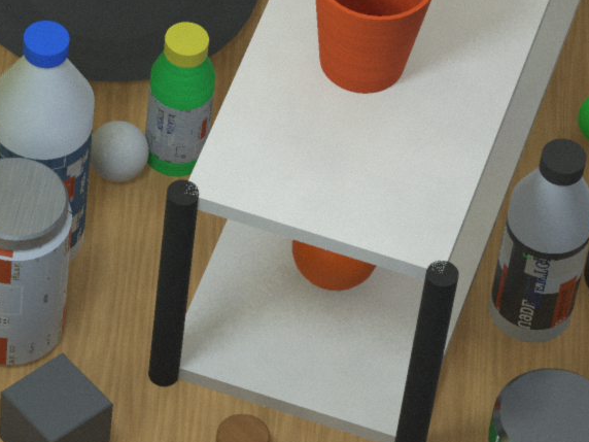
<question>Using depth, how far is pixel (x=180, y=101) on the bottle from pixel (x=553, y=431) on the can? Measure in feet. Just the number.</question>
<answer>1.1</answer>
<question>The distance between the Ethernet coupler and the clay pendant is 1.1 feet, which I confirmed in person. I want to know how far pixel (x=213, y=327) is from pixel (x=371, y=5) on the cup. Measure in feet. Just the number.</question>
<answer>0.8</answer>
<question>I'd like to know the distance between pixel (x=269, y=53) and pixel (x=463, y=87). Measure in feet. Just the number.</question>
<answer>0.4</answer>
